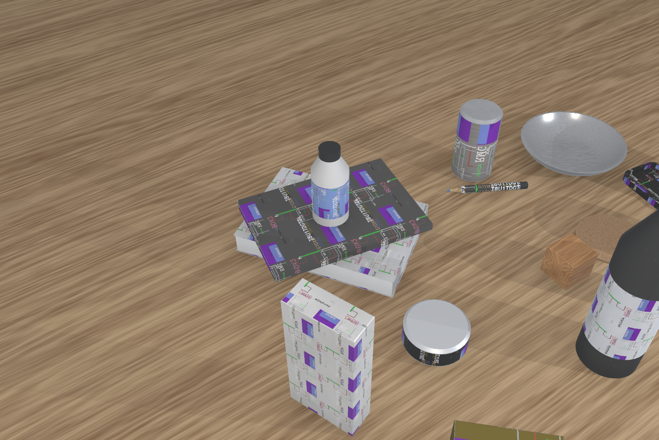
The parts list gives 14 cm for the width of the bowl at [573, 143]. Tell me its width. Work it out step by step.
Real span ≈ 14.0 cm (given)
No estimate is needed, so the answer is 14.0 cm.
